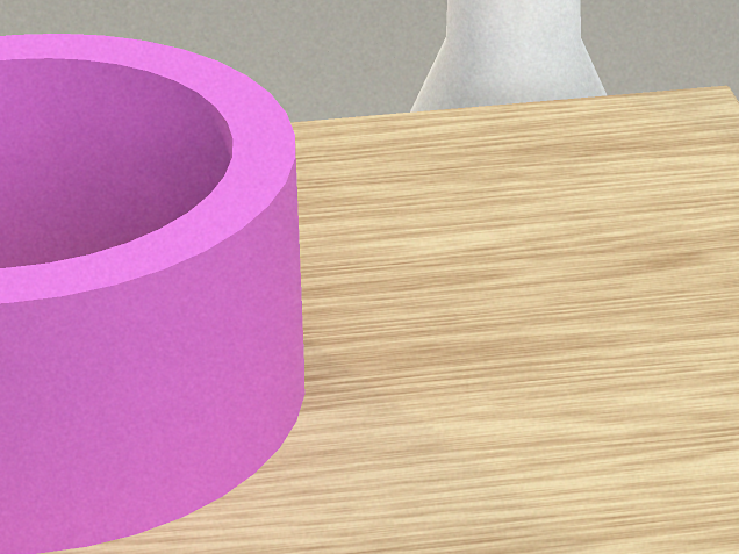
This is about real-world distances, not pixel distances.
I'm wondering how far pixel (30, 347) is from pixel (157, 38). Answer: About 3.005 m apart.
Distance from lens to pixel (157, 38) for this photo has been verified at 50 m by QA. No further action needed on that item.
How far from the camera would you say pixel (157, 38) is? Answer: That 50 m doesn't fit this picture. I'd estimate 3.341 m.
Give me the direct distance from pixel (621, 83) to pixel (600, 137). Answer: Close to 2.709 m.
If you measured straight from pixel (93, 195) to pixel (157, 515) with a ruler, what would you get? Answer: Just about 0.082 m.
